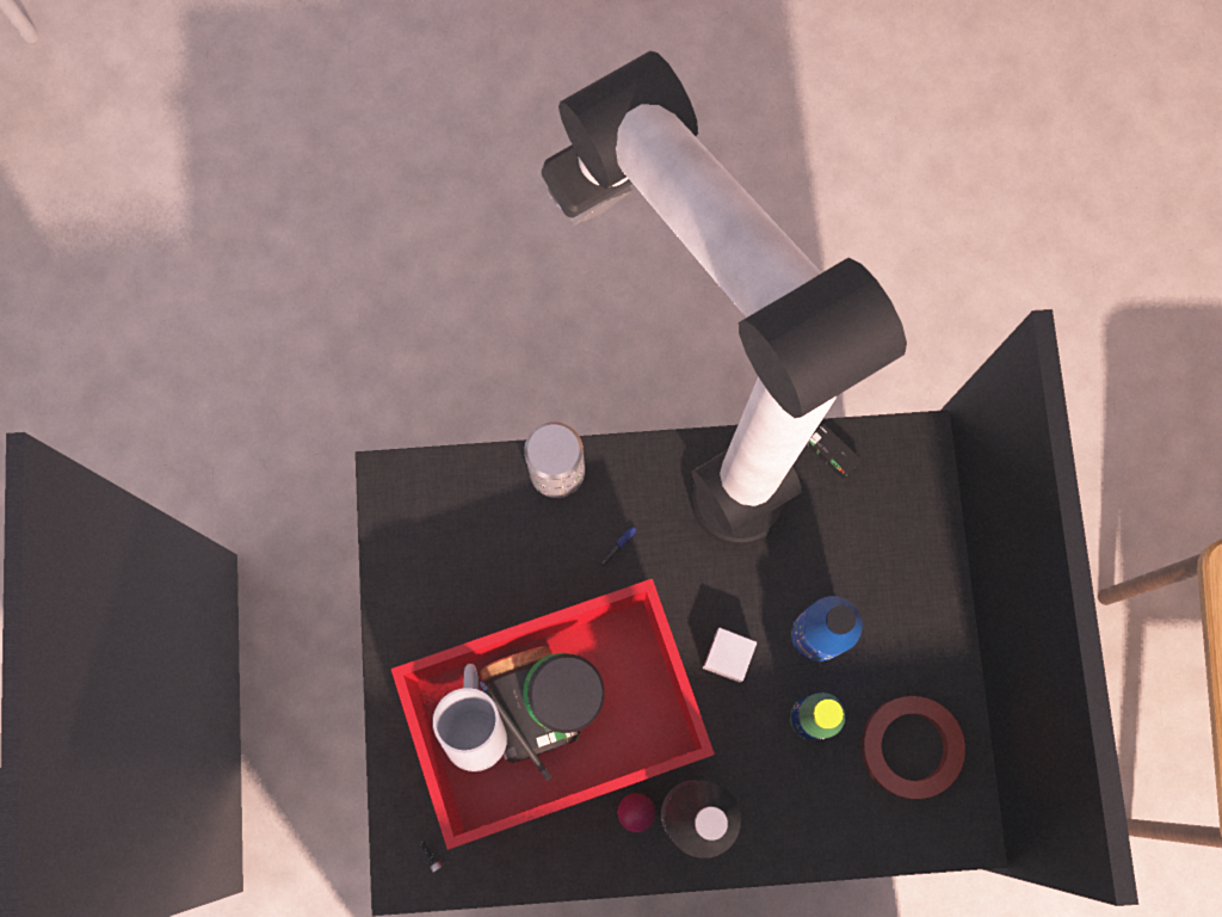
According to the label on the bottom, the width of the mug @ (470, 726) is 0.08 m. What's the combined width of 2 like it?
0.16 m

